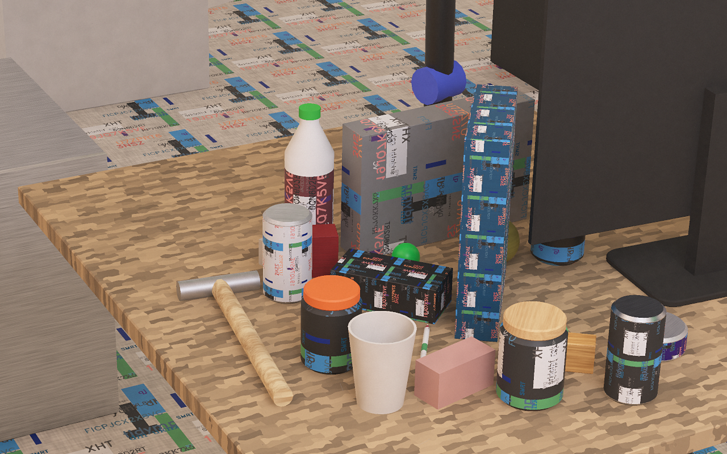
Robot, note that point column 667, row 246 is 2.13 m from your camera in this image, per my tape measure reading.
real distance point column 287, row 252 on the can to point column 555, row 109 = 0.34 m
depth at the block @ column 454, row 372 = 1.79 m
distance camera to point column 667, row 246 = 2.13 m
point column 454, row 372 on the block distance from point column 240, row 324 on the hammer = 0.26 m
